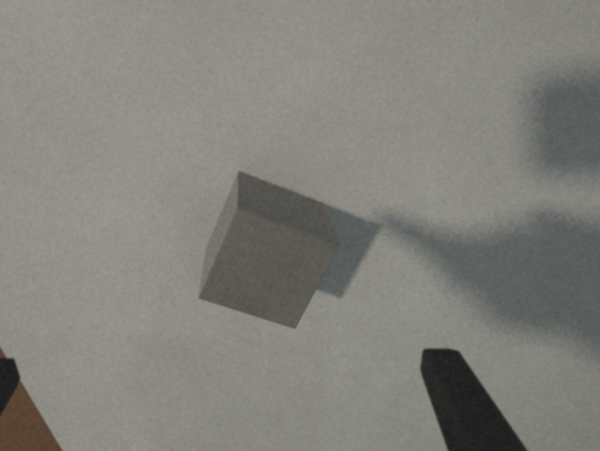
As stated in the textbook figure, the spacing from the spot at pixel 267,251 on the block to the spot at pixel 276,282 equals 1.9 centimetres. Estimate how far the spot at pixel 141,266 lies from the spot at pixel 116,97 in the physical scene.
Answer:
10.6 centimetres
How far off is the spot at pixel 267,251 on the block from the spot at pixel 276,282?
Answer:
1.9 centimetres
